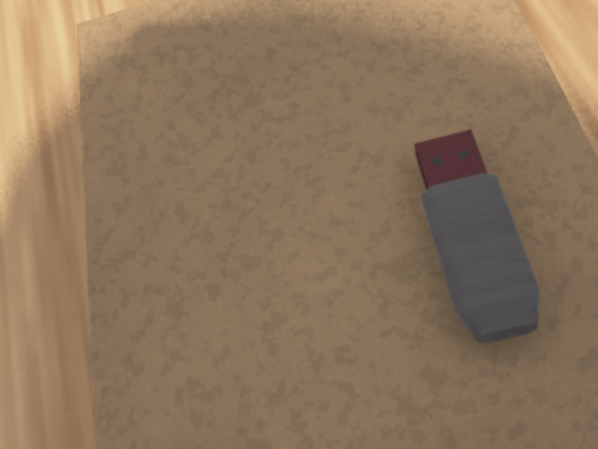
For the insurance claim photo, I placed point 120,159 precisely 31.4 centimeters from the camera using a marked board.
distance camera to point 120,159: 31.4 centimeters
